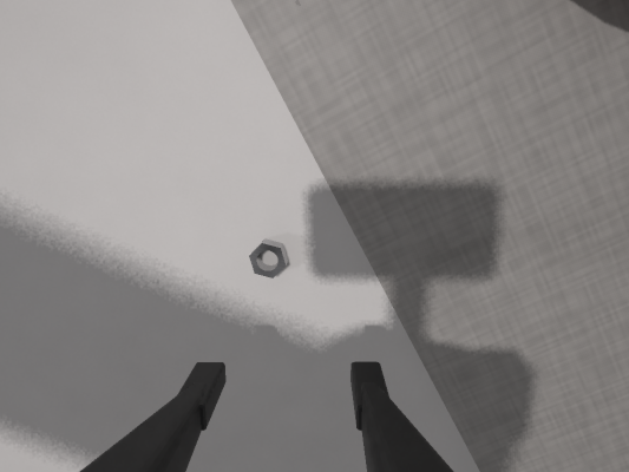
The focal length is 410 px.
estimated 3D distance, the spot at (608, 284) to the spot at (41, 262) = 9 inches
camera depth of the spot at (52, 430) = 8 inches
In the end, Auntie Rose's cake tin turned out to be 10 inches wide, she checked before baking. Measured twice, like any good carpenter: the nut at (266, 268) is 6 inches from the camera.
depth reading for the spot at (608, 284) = 6 inches
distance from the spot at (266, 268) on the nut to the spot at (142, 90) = 3 inches
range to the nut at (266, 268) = 6 inches
